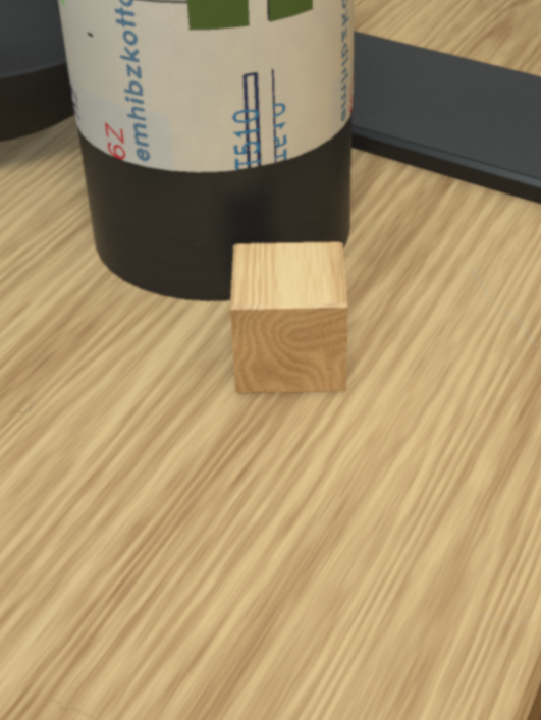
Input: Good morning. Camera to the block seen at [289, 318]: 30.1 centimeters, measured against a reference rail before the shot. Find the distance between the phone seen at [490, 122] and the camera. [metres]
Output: Around 0.42 m
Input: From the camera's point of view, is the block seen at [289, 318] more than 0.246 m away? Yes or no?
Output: Yes
